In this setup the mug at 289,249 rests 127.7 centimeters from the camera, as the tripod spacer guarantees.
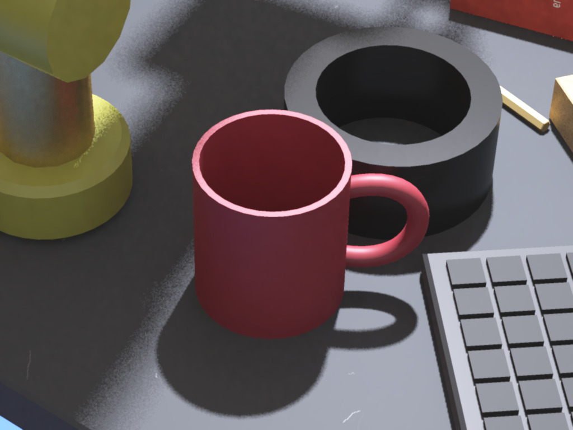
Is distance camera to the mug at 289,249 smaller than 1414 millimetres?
Yes.
